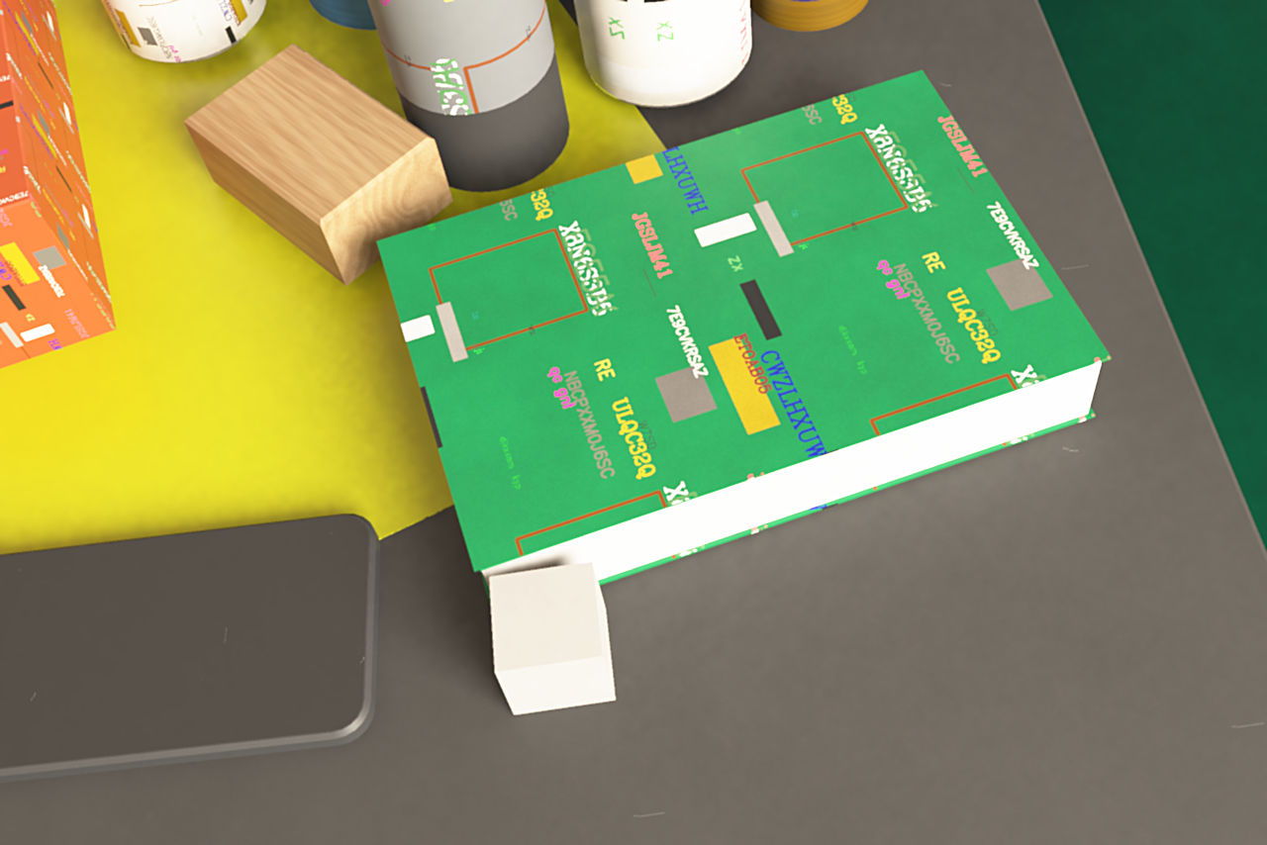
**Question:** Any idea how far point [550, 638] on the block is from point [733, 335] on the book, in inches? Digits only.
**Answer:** 4.5

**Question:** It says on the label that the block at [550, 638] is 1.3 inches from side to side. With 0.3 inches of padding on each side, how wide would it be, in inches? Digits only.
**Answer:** 1.9

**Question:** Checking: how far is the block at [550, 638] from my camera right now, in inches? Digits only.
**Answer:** 16.6

